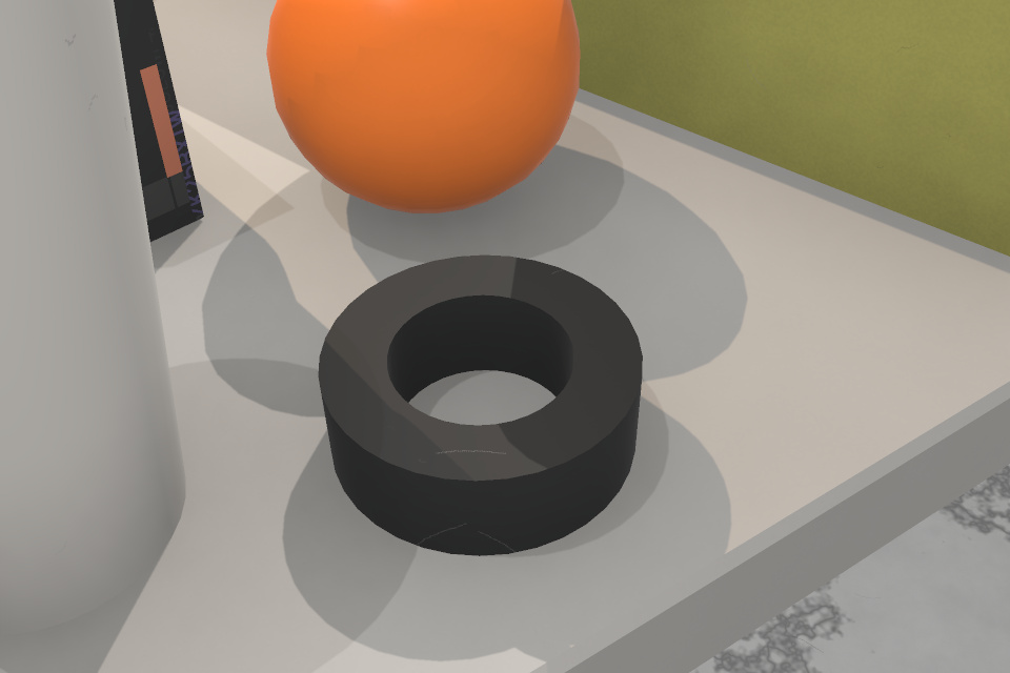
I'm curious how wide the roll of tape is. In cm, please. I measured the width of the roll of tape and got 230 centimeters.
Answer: That 230 centimeters doesn't fit this picture. I'd estimate 5.2 centimeters.
